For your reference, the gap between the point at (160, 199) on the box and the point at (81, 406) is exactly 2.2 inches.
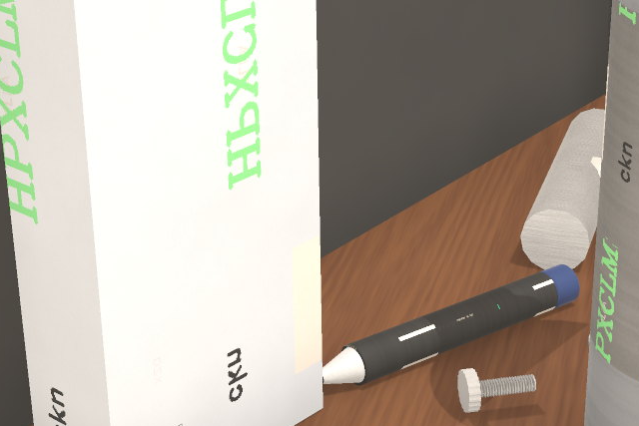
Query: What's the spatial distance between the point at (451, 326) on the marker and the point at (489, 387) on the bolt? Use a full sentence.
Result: Measured in 3D, the distance from the point at (451, 326) on the marker to the point at (489, 387) on the bolt is 1.2 inches.
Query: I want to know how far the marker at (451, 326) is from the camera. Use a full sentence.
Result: Seen from the camera, the marker at (451, 326) lies at a depth of 18.4 inches.
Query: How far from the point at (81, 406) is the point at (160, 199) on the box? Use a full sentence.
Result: The distance from the point at (160, 199) on the box to the point at (81, 406) is 2.2 inches.
